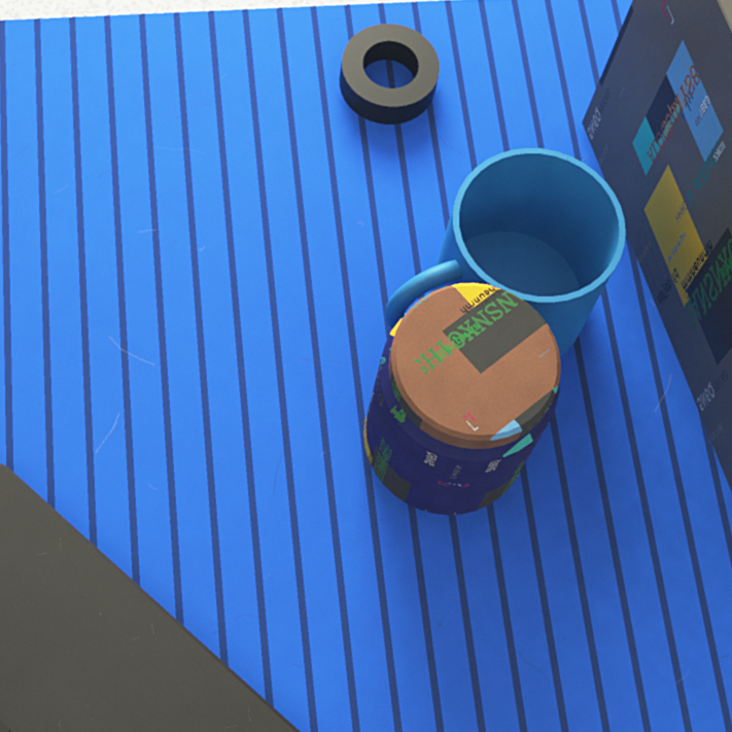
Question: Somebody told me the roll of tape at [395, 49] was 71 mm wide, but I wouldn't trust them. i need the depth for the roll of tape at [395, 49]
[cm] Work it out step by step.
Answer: Physical span ~ 5.5 cm
Edge pixels: (341, 66), (437, 82)
Span in the image = sqrt((437 - 341)**2 + (82 - 66)**2) = 97 px
Focal length ~ 1490 px
Distance from the camera = focal length * physical span / span in the image = 1490 * 5.5 / 97 = 84.5 cm
